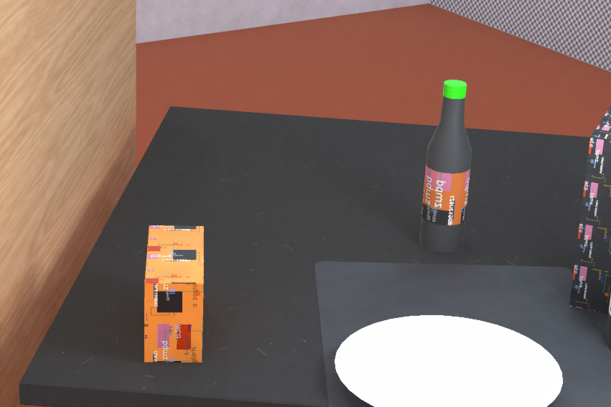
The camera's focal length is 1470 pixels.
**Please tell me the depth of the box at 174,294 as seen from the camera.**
Around 163 cm.

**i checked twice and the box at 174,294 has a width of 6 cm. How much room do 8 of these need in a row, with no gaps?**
It works out to 48 cm.

